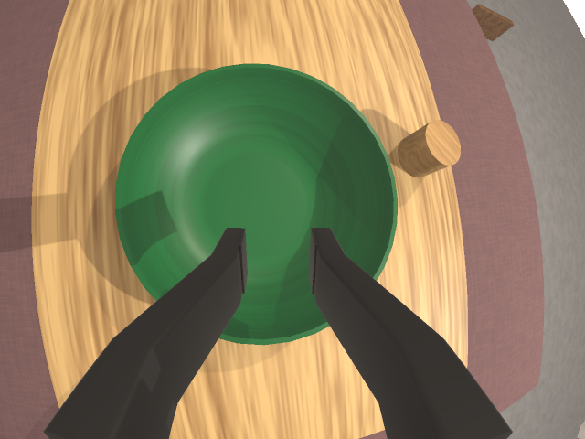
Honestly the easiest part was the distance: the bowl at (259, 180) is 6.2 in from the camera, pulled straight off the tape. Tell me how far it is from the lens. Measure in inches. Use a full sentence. The camera sees the bowl at (259, 180) at a depth of 6.2 in.
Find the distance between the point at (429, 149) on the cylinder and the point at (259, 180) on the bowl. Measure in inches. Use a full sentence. The straight-line distance between the point at (429, 149) on the cylinder and the point at (259, 180) on the bowl is 3.7 in.
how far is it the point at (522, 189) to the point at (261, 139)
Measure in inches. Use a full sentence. Going straight from the point at (522, 189) to the point at (261, 139) covers 9 in.
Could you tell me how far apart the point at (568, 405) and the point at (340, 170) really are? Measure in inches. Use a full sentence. The point at (568, 405) and the point at (340, 170) are 80.8 in apart.
